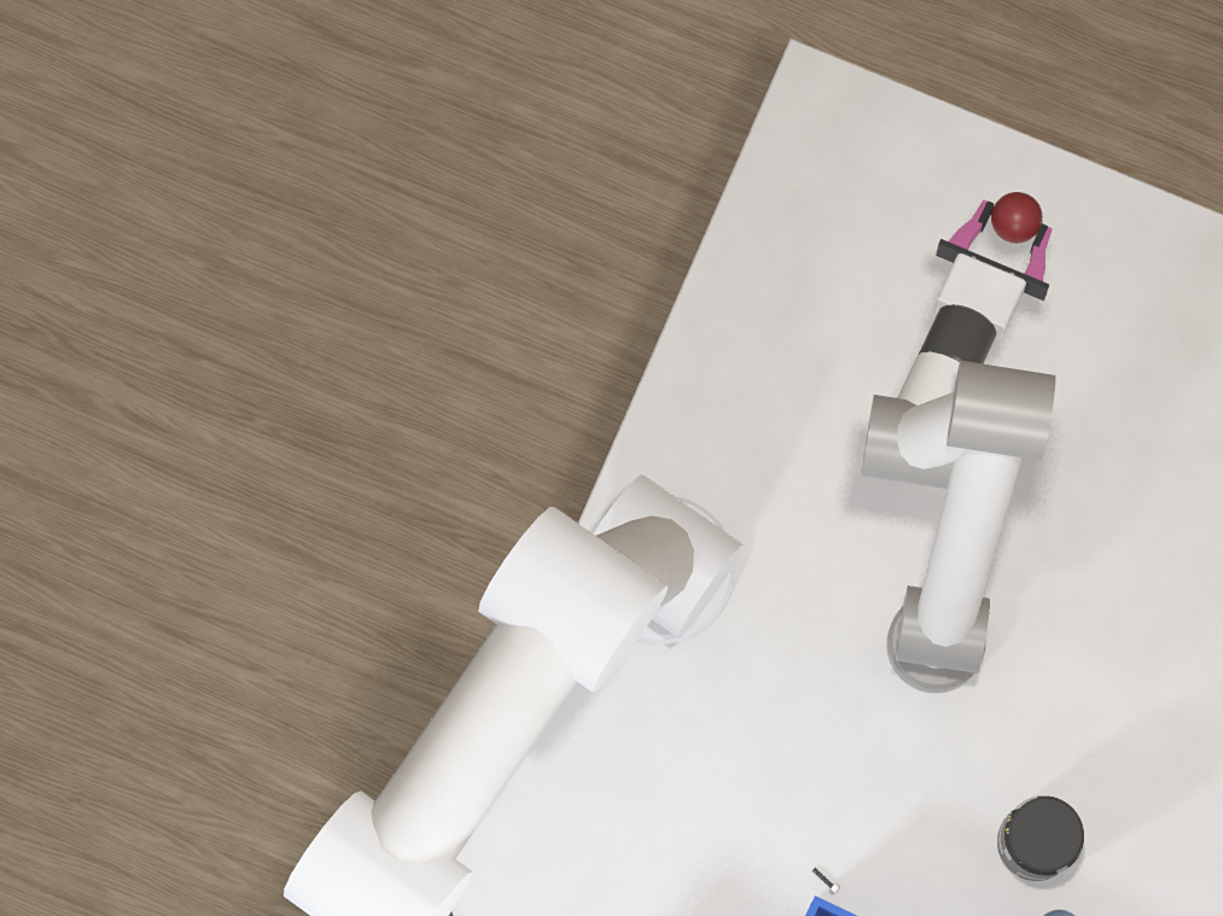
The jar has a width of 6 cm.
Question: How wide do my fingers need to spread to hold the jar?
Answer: 6 cm

